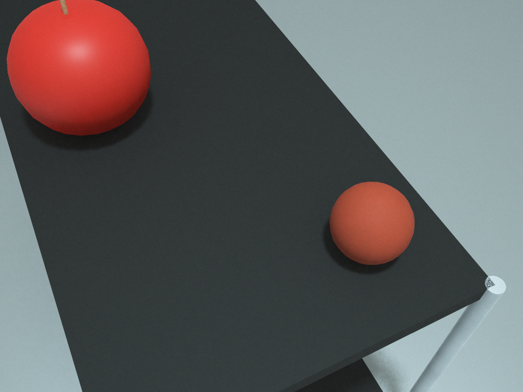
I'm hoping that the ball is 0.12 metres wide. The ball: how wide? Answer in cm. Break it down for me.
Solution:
Distance ~ 26.0 cm
Edge pixels: (330, 223), (414, 223)
Size in pixels = 414 - 330 = 84 px
Focal length ~ 560 px
Physical size = distance * size in pixels / focal length = 26.0 * 84 / 560 = 3.9 cm
